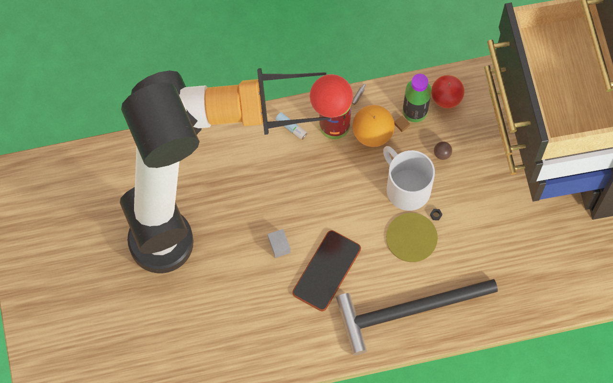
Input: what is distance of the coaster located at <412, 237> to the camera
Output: 2.75 metres
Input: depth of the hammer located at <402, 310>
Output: 2.68 metres
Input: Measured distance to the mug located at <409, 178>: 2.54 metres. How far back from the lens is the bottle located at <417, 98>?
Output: 2.49 metres
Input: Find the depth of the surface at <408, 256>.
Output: 2.49 metres
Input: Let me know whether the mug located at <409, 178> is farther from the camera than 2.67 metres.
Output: no
